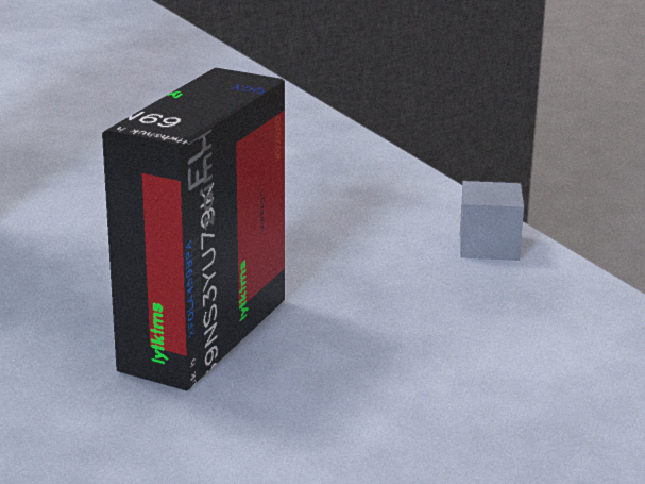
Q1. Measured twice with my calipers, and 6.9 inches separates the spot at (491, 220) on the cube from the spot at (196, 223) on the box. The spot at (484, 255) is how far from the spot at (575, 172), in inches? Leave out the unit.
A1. 120.3

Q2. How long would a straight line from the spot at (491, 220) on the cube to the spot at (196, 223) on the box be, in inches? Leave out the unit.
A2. 6.9

